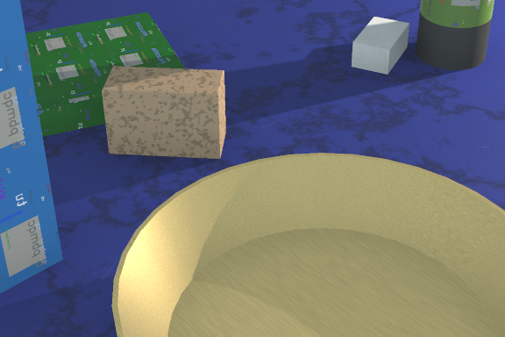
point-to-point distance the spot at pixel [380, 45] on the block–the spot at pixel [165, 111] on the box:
8.4 in
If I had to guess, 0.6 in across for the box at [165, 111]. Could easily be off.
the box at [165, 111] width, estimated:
3.4 in
